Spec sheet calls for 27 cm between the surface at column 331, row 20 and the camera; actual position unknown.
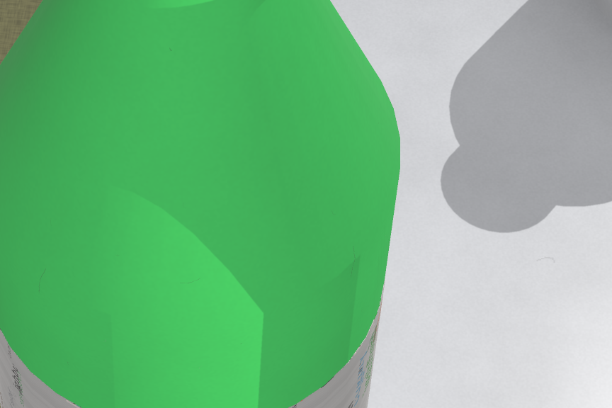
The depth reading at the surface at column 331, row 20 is 37 cm.
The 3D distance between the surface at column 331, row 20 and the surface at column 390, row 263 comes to 24 cm.
